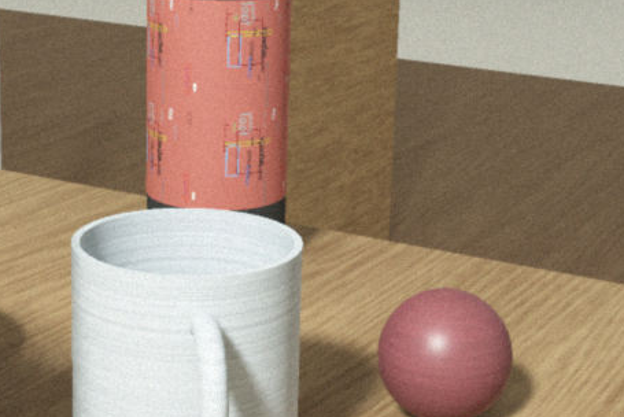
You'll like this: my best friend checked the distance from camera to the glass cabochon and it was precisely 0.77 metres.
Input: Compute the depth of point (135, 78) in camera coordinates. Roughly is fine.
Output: 4.98 metres.
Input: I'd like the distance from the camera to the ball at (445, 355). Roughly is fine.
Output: 0.64 metres.
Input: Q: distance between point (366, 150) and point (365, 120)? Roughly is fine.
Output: 0.07 metres.
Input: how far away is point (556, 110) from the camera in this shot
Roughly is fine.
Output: 4.72 metres.
